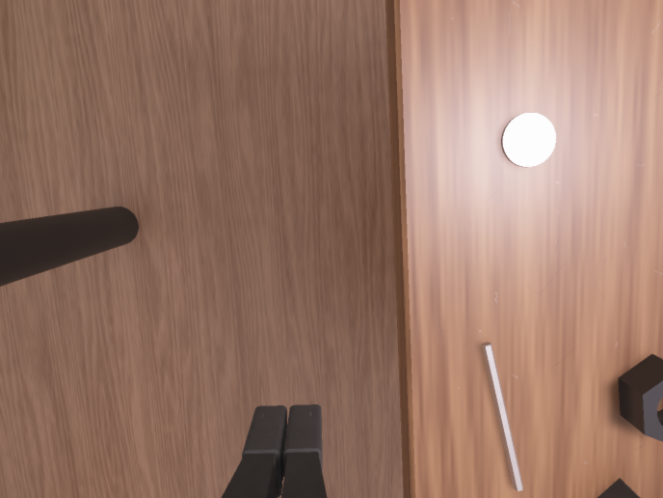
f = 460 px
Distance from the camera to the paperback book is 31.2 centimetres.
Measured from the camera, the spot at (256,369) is 111.8 centimetres away.
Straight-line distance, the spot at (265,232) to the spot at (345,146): 26.9 centimetres.
